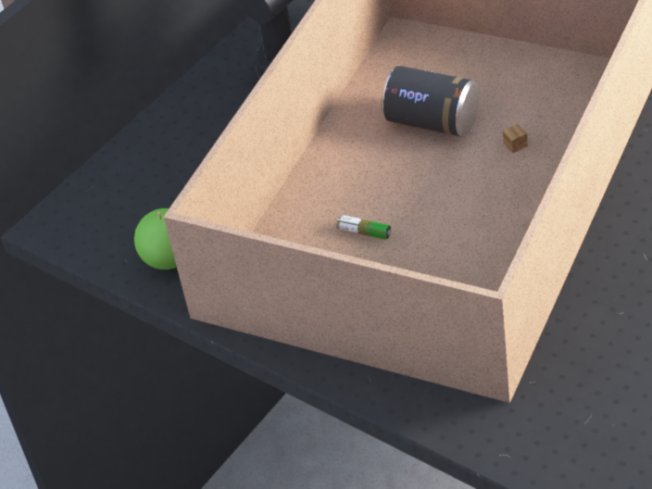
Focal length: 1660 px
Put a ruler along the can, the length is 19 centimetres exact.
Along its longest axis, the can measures 19 centimetres.
